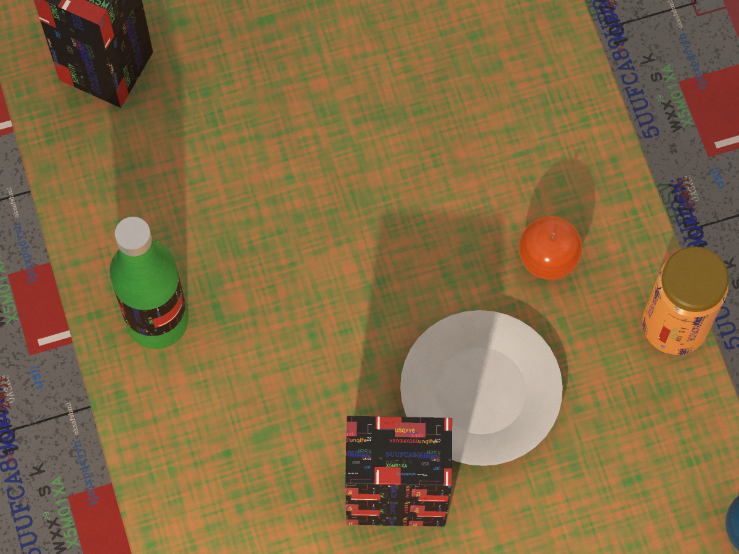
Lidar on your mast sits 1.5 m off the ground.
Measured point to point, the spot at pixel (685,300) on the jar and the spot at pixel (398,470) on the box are 0.3 m apart.
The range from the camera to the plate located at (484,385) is 2 m.
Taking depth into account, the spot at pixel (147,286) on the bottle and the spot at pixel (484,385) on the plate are 0.34 m apart.
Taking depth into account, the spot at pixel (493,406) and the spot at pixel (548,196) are 0.22 m apart.
